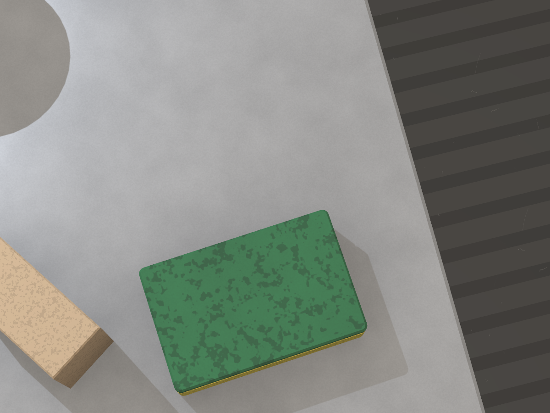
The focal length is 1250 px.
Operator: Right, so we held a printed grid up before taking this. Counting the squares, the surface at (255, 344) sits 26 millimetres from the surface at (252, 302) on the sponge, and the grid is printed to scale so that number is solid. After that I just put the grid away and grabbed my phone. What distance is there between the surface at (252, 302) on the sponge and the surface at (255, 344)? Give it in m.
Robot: 0.026 m
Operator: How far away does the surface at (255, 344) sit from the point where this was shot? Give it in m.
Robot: roughly 0.773 m
